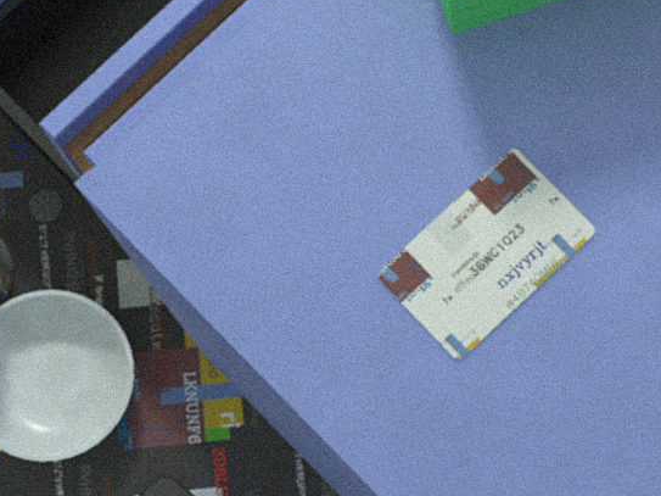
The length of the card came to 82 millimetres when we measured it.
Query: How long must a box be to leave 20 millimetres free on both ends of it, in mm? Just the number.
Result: 122
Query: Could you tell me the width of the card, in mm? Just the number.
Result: 51
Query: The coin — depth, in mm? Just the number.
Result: 1449
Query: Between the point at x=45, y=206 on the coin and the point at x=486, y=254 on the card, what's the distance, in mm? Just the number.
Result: 542
